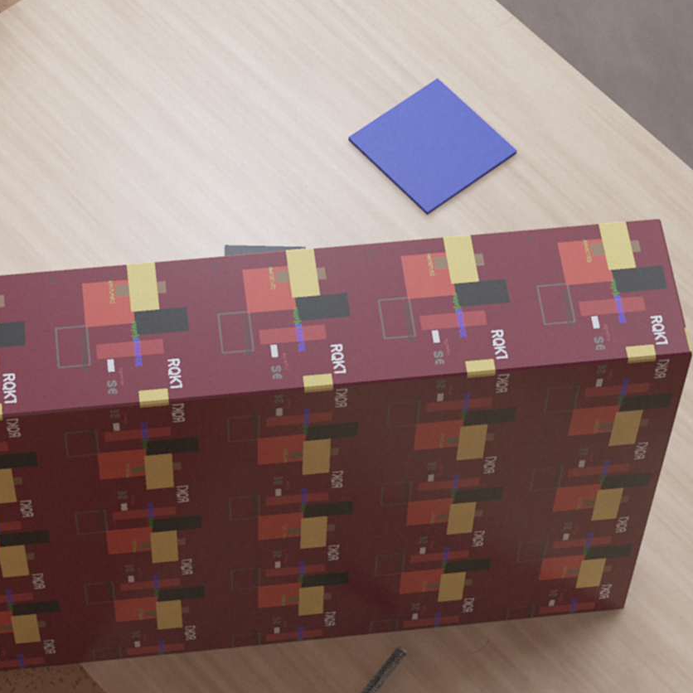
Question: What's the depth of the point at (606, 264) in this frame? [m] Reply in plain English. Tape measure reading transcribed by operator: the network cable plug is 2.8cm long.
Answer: Depth: 0.841 meters.

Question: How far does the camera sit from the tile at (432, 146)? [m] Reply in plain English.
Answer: It's roughly 1.098 meters from the lens.

